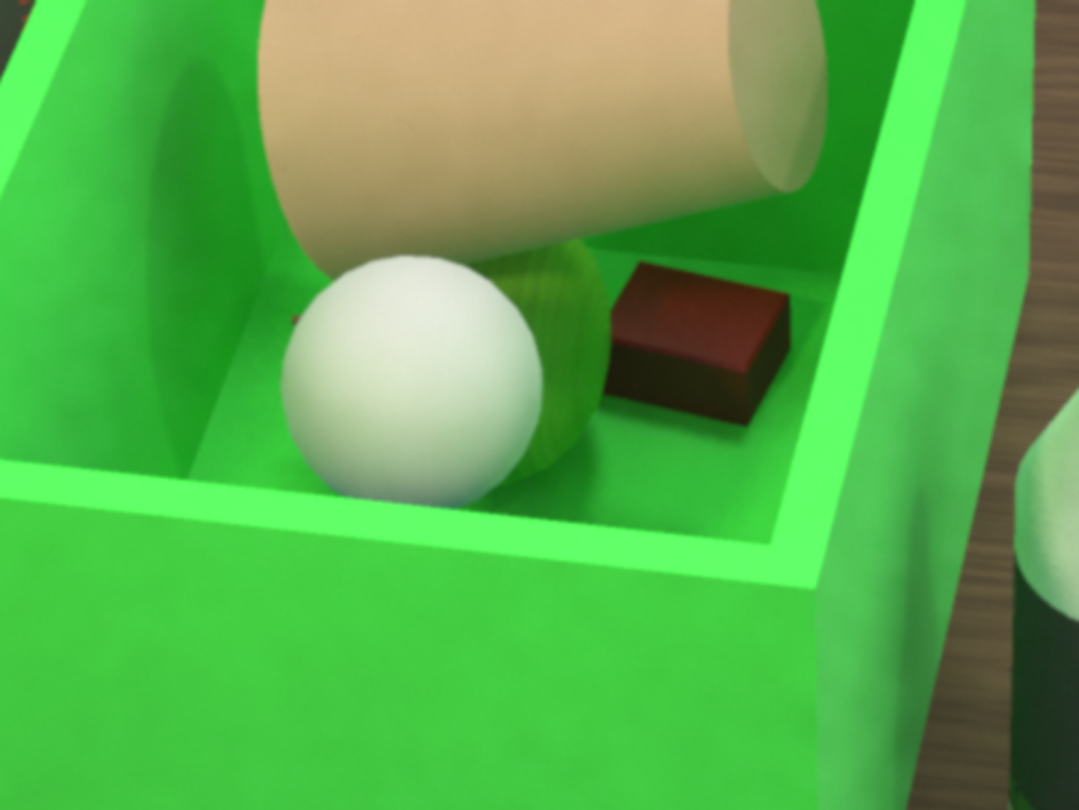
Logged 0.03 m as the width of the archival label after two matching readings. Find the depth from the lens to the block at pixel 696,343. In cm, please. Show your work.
Actual span: about 4.4 cm
Edge pixels: (611, 325), (783, 363)
Span in the image = sqrt((783 - 611)^2 + (363 - 325)^2) = 176 px
Focal length: about 5540 px
Depth = focal length * actual span / span in the image = 5540 * 4.4 / 176 = 138.5 cm
